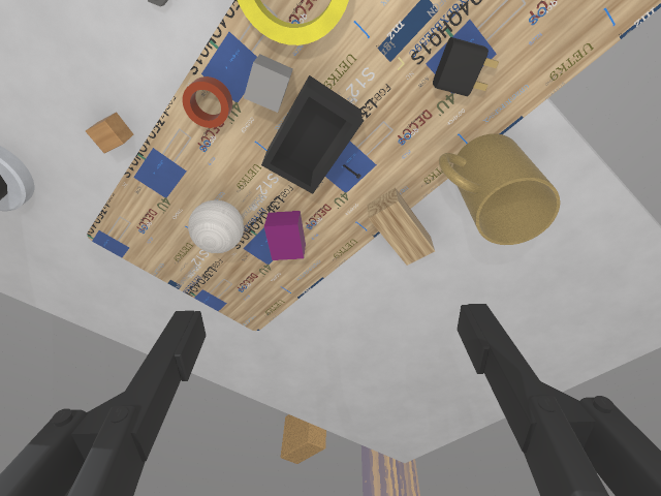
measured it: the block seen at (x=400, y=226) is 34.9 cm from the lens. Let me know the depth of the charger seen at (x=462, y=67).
27.2 cm from the camera.
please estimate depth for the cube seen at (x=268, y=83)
That's 27.3 cm.
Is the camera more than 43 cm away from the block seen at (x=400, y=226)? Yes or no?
No
